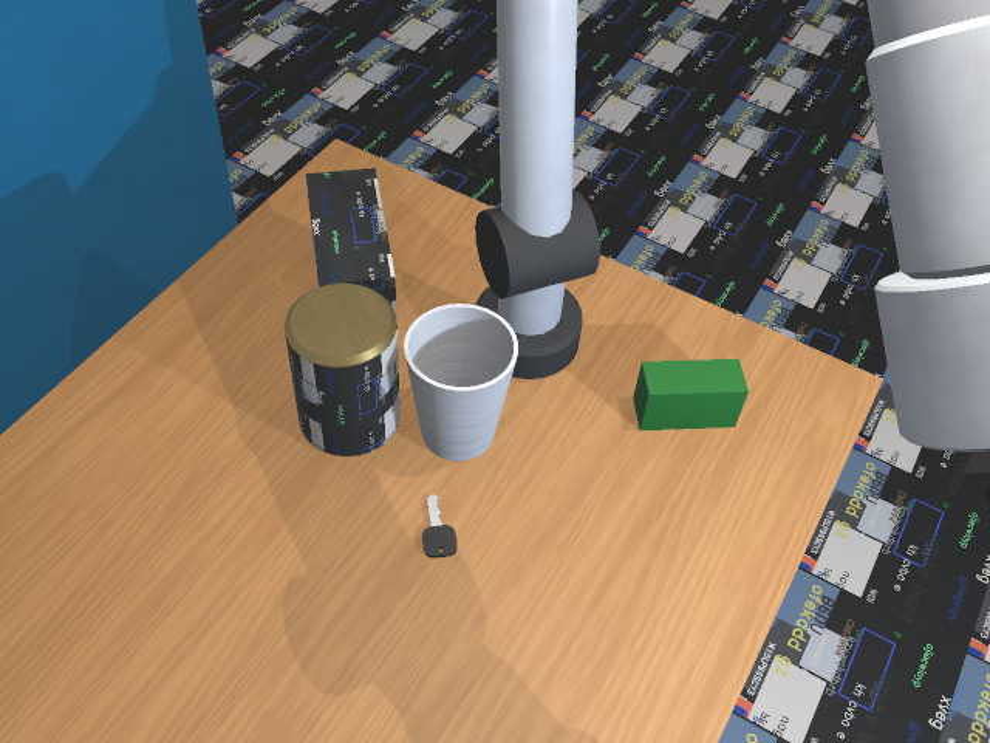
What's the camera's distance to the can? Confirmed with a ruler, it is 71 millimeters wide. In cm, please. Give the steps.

Real span ≈ 7.1 cm (given)
Endpoints: (291, 372), (398, 367)
Span in pixels = √((398 − 291)² + (372 − 367)²) = 107 px
Focal length ≈ 1050 px
Distance = focal length × real span / span in pixels = 1050 × 7.1 / 107 = 69.7 cm
